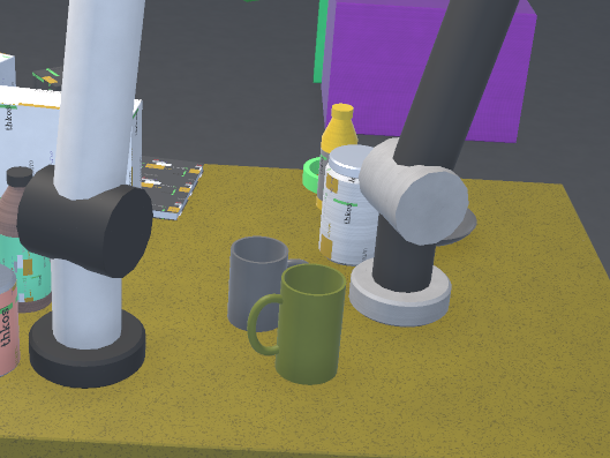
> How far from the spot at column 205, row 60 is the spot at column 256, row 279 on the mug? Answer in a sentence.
It comes to 318 centimetres.
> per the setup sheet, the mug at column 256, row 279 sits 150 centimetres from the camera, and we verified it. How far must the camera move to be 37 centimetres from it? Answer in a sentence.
That comes to 113 centimetres.
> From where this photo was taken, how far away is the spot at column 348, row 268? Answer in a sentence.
The camera is 171 centimetres from the spot at column 348, row 268.
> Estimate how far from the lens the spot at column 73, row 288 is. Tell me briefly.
Depth: 137 centimetres.
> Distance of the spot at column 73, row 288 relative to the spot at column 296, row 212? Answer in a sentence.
It comes to 56 centimetres.
